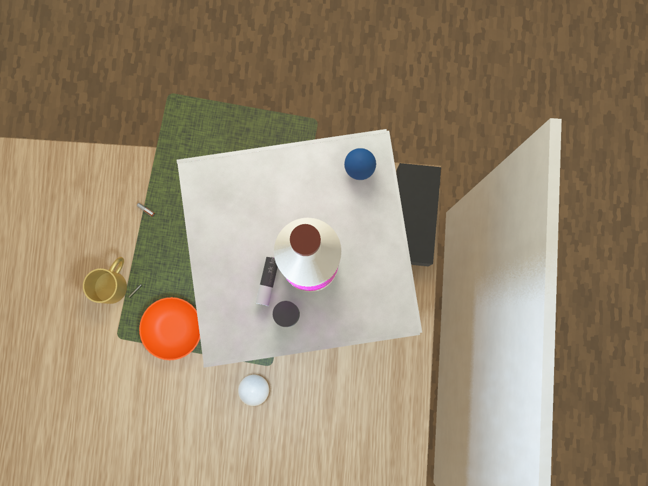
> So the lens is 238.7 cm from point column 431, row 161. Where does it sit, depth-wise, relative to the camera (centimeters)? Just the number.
238.7
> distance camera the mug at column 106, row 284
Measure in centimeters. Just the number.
162.2
